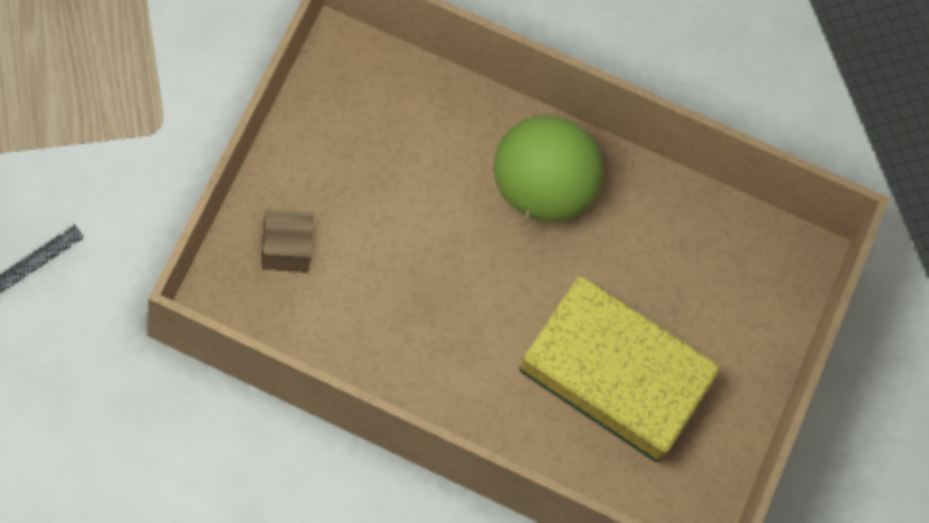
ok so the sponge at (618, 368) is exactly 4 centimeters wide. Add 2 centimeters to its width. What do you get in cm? 6 centimeters
